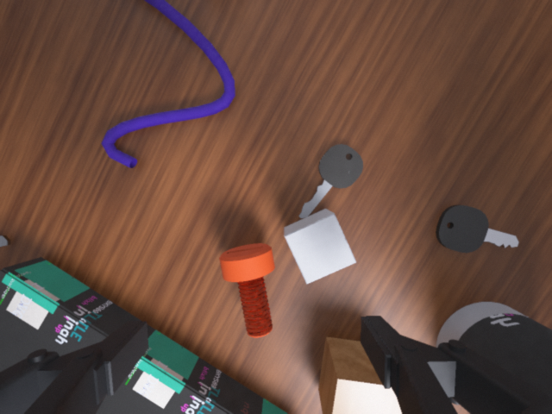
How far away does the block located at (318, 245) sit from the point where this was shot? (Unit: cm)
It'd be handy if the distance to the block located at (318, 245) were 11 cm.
Roughly 13.3 cm.
